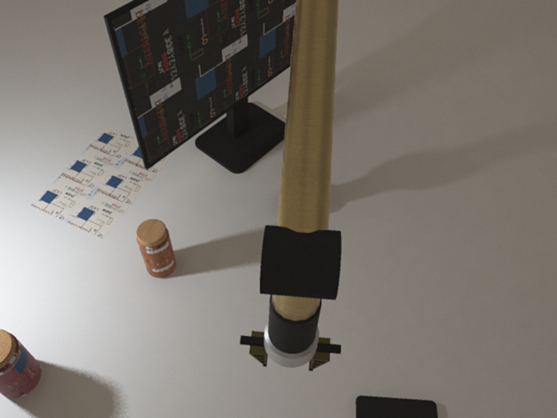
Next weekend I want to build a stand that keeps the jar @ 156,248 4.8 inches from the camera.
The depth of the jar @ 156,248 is 41.8 inches.
